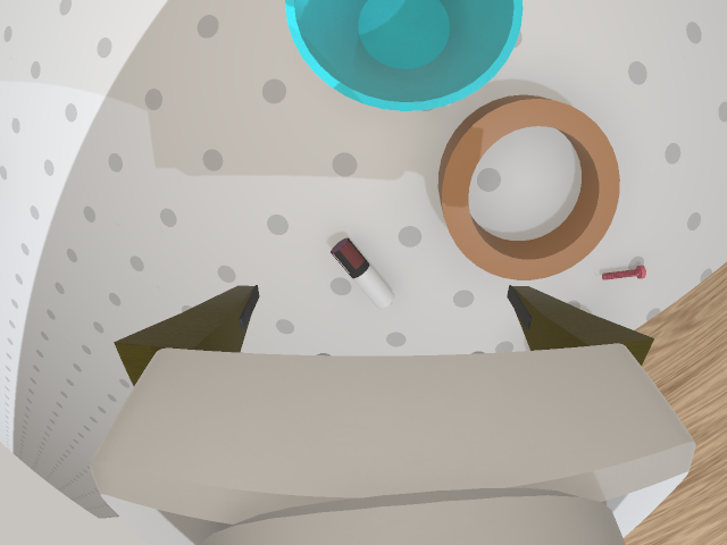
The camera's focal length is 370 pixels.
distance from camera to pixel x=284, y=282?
Approx. 25 cm
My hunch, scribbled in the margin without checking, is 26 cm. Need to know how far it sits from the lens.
Approx. 25 cm
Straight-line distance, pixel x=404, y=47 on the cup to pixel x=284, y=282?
Approx. 17 cm
